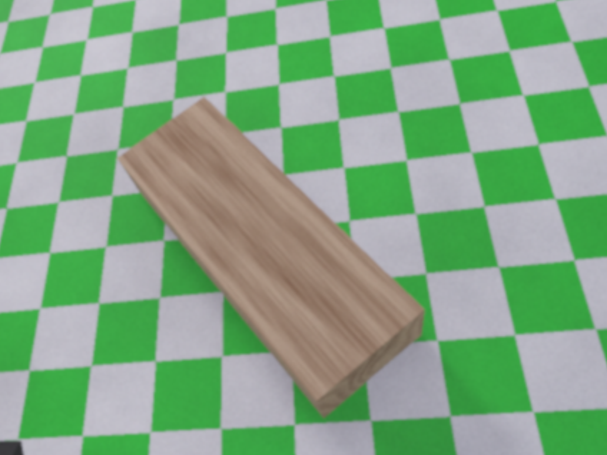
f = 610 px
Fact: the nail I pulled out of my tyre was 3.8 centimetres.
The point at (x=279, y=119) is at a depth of 21 centimetres.
